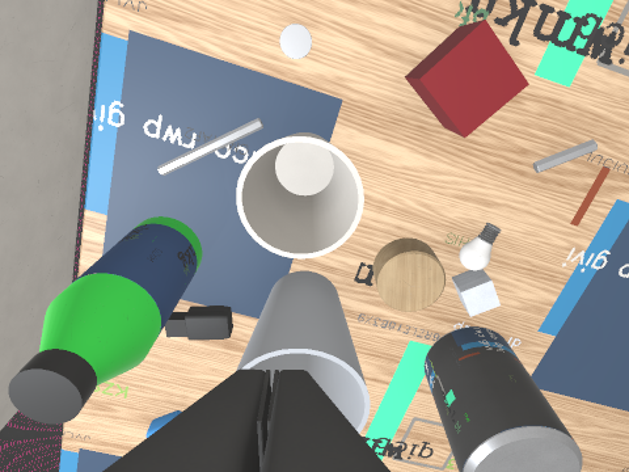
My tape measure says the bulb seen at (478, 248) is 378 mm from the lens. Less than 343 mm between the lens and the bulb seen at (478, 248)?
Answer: No.
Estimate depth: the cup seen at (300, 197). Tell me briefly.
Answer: The camera is separated from the cup seen at (300, 197) by 375 mm.
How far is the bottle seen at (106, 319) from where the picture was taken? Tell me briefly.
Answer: The bottle seen at (106, 319) sits 259 mm from the camera.
